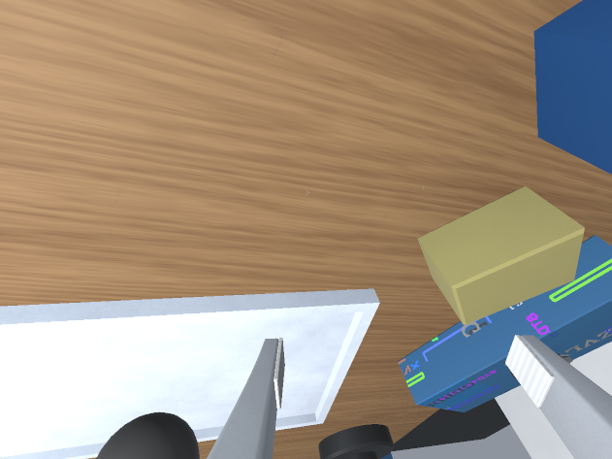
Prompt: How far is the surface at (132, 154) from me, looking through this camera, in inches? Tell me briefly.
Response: About 3.9 in from the camera.

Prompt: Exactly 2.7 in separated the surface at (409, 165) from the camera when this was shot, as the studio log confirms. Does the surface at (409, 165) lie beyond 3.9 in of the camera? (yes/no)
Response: no

